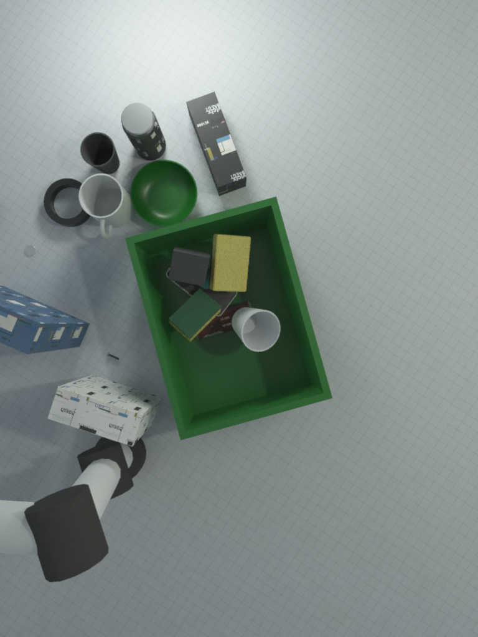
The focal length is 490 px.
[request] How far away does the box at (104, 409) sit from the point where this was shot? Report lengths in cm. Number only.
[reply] 89
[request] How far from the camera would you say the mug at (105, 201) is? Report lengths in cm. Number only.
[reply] 110
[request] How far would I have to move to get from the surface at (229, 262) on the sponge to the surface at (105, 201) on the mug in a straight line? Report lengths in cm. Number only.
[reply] 35
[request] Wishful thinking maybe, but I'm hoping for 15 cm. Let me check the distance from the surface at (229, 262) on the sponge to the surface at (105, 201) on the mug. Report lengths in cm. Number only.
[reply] 35
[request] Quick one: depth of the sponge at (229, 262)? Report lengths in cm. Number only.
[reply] 97
